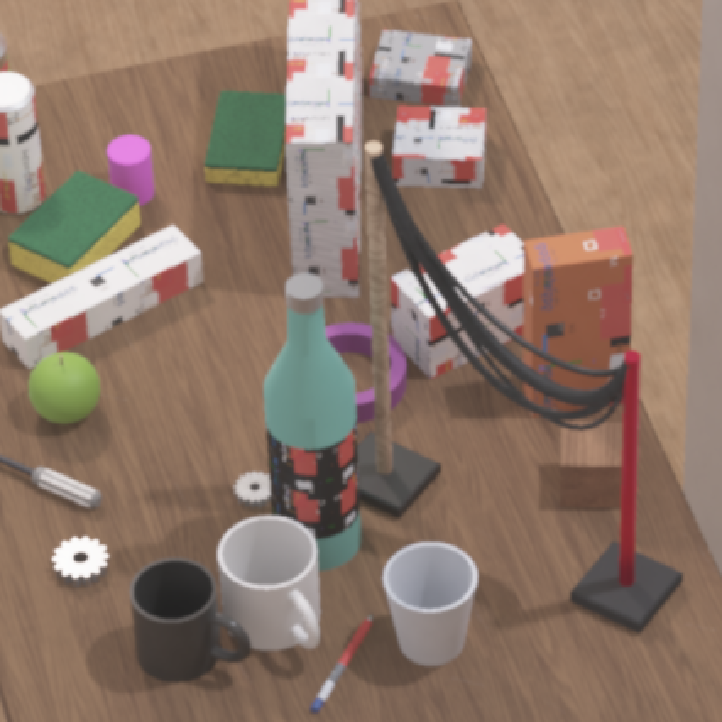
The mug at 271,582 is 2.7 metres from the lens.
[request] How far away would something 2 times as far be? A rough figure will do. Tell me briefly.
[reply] That comes to 5.4 metres.
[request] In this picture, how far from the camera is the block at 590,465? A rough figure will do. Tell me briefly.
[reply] Relative to the camera, the block at 590,465 sits at a depth of 2.7 metres.
